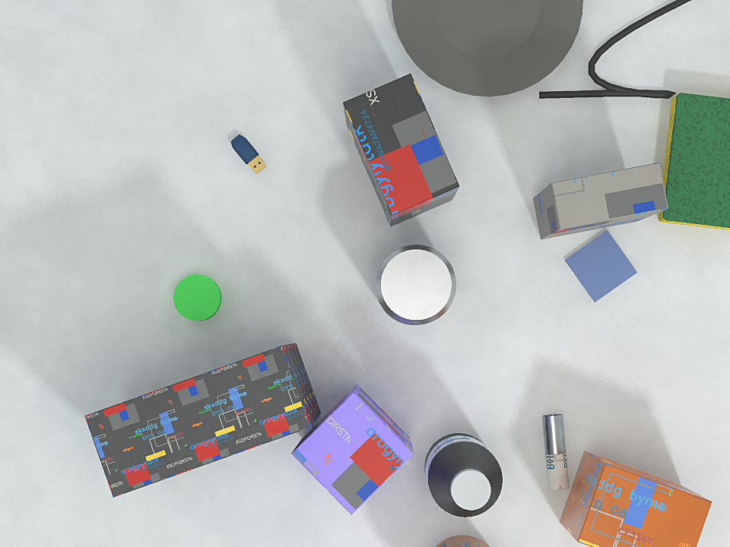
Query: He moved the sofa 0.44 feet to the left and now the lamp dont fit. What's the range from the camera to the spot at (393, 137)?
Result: 4.8 feet.
